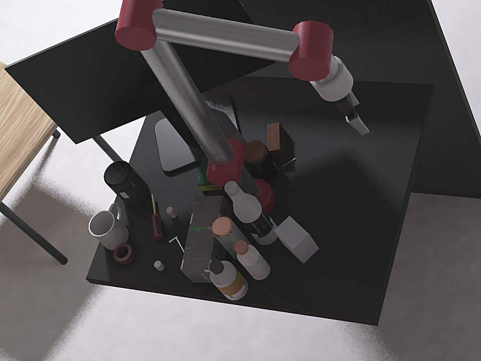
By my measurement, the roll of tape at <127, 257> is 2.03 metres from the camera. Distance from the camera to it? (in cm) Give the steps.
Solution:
Distance = 203.0 cm (as stated)
No estimate is needed, so the answer is 203.0 cm.
